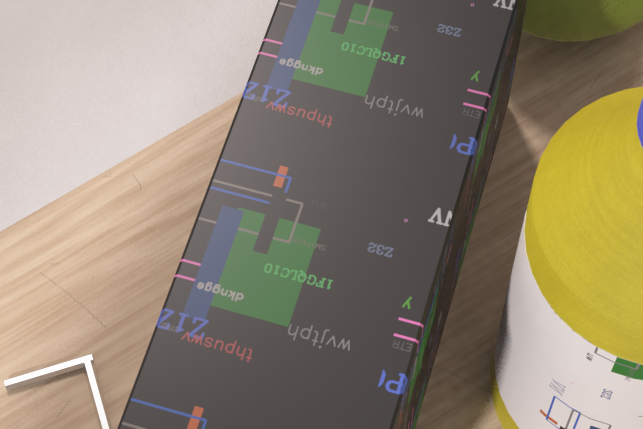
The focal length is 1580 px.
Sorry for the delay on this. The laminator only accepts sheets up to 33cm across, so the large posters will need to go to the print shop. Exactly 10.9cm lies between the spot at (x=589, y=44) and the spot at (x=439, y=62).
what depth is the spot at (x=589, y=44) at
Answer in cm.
42.9
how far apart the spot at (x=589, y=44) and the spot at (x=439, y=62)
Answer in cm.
10.9
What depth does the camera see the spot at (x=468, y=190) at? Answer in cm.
34.1
